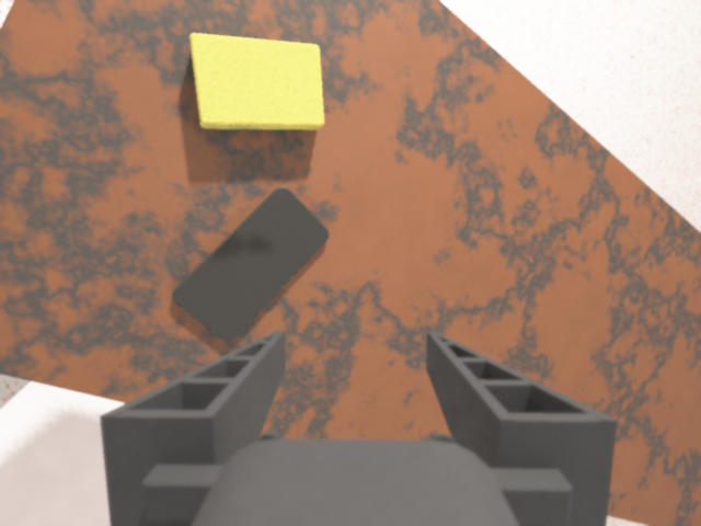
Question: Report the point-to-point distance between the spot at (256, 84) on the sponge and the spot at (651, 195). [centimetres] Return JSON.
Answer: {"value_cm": 60.8}

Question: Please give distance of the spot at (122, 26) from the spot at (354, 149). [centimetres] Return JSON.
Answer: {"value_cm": 22.7}

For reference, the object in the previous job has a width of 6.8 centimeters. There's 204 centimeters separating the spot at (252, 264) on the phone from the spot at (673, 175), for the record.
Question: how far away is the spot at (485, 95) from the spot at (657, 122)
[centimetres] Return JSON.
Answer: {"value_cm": 164.6}

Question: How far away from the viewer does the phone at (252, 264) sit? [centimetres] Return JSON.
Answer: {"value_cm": 35.9}

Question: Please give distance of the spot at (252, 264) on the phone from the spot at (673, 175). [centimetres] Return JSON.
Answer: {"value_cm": 204}

